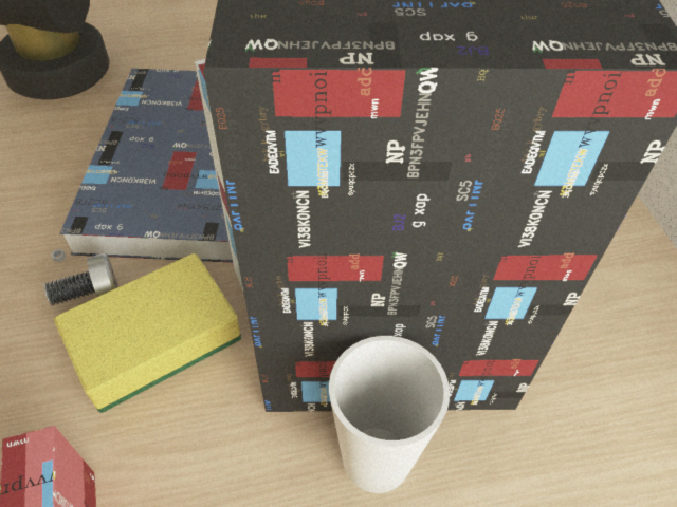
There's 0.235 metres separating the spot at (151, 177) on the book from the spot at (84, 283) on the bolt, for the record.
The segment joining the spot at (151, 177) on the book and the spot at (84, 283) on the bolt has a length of 0.235 metres.
